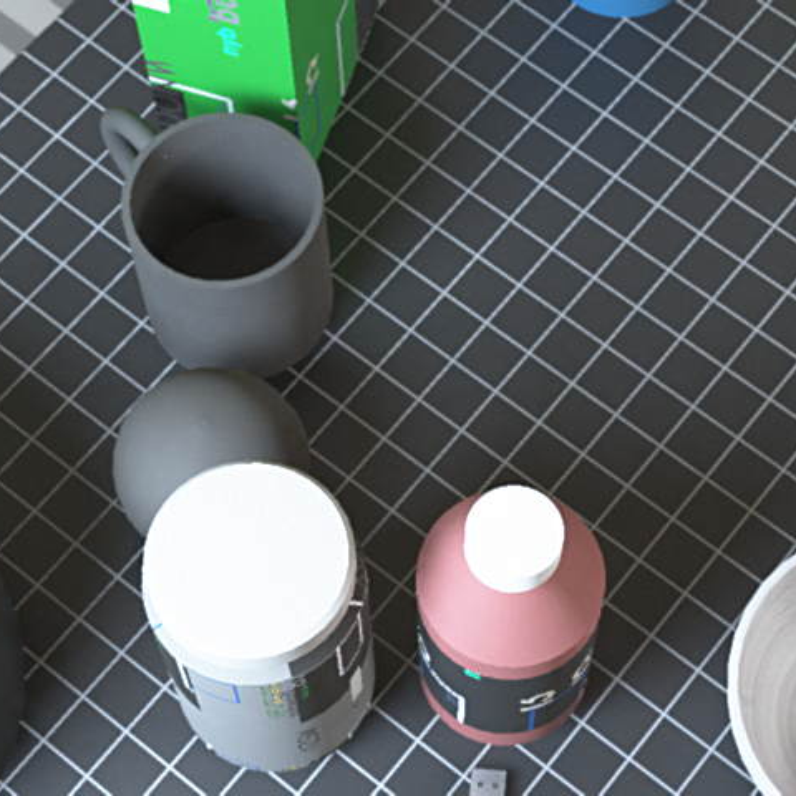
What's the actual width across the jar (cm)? 6.8 centimetres
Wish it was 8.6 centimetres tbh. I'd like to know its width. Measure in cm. 6.8 centimetres
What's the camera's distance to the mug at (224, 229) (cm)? 87 centimetres
